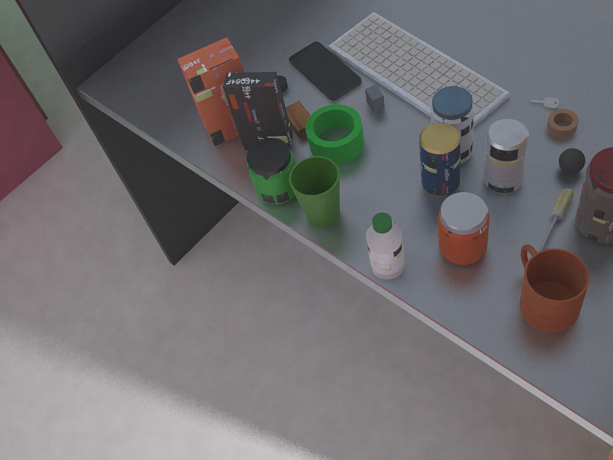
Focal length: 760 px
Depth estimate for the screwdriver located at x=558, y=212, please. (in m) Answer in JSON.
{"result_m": 1.223}

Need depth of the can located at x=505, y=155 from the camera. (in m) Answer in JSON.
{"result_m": 1.196}

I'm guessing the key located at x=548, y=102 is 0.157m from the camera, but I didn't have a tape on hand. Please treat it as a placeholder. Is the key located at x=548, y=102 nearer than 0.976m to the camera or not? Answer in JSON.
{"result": false}

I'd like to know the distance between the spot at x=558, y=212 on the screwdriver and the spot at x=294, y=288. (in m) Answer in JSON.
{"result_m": 0.982}

